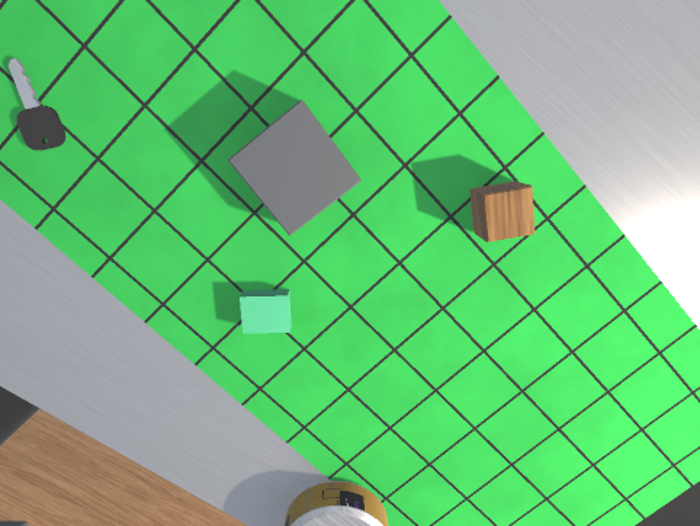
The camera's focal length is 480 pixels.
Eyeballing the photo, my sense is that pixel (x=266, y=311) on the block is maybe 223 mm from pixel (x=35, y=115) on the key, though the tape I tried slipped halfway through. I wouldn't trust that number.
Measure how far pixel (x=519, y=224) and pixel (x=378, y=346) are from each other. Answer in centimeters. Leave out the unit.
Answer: 13.2
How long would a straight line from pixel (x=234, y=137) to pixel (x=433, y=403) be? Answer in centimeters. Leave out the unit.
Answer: 24.3
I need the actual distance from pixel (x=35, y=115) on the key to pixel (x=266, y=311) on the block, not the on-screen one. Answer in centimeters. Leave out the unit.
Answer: 19.1
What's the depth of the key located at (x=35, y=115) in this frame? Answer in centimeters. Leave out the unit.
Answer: 30.1
